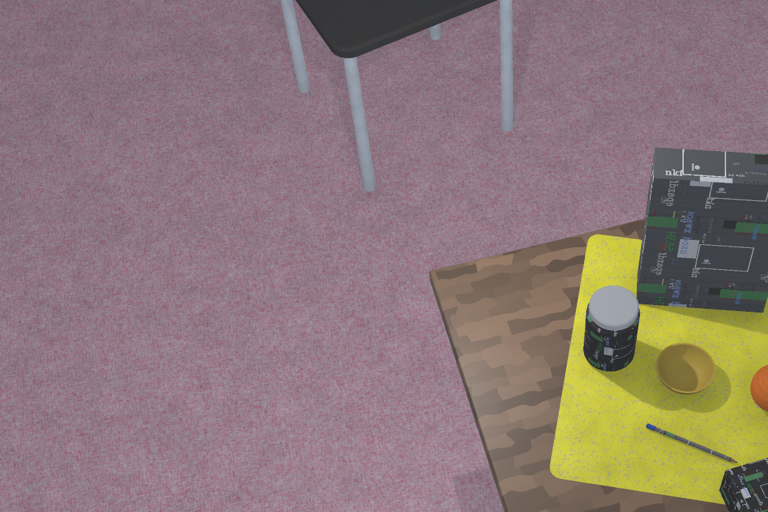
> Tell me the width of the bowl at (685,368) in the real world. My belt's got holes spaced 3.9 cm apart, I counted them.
About 9 cm.
